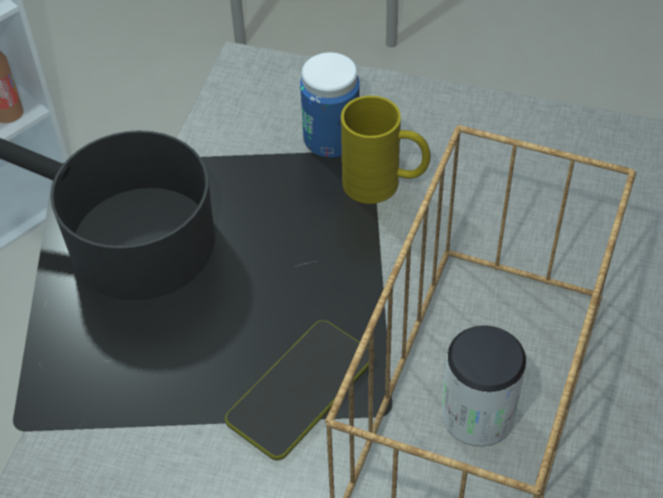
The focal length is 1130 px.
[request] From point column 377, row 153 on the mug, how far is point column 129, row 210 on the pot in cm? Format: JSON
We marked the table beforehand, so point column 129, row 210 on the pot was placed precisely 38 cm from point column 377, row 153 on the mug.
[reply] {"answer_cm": 38}
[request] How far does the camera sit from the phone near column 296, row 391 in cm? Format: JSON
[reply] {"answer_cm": 147}
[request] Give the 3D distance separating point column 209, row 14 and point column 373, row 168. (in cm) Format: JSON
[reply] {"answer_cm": 225}
